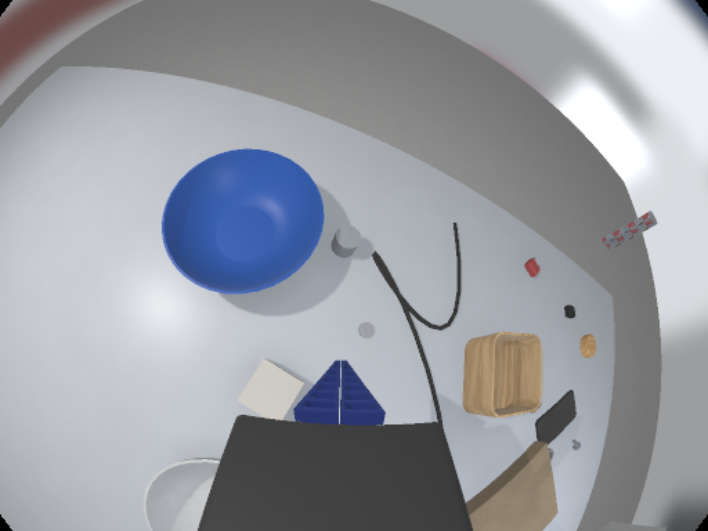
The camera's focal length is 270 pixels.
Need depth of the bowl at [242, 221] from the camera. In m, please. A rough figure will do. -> About 0.33 meters
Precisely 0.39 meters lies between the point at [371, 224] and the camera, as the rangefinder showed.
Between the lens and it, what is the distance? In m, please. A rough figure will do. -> 0.39 meters
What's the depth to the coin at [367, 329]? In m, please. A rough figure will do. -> About 0.33 meters
